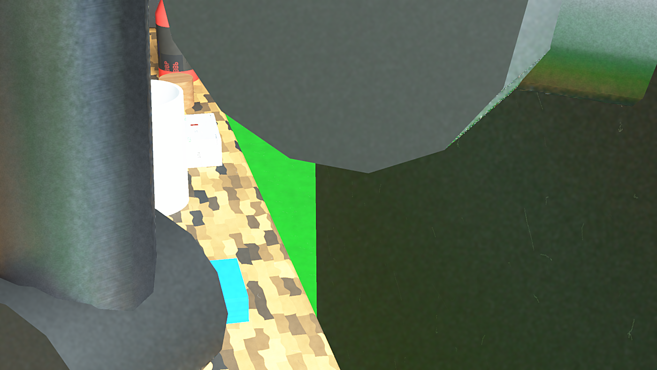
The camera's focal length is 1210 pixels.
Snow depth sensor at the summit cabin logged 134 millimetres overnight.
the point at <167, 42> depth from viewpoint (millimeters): 1372
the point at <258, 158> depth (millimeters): 3515
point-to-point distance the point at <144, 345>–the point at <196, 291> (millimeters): 49
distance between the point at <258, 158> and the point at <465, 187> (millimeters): 2301
